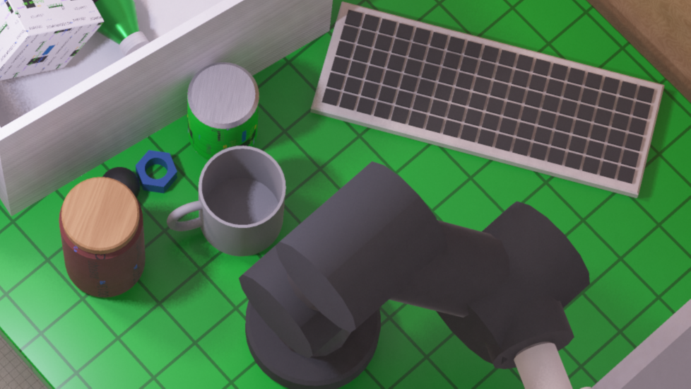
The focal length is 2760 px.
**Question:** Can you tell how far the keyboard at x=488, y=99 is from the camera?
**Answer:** about 295 centimetres

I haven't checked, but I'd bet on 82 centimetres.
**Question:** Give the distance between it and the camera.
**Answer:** about 295 centimetres

